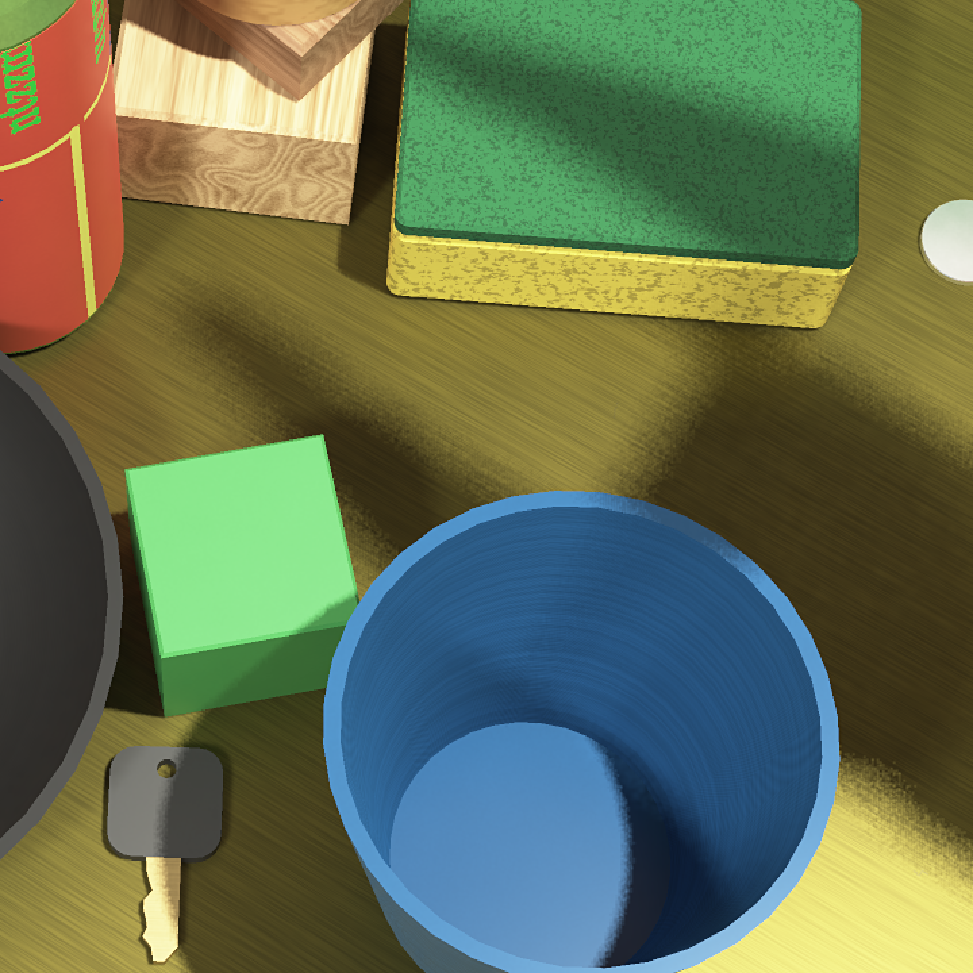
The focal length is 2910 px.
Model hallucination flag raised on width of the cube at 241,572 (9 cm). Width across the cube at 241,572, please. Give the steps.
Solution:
Depth ~ 56.6 cm
Edge pixels: (140, 594), (349, 556)
Size in the image = sqrt((349 - 140)**2 + (594 - 556)**2) = 212 px
Physical size = depth * size in the image / focal length = 56.6 * 212 / 2910 = 4.1 cm
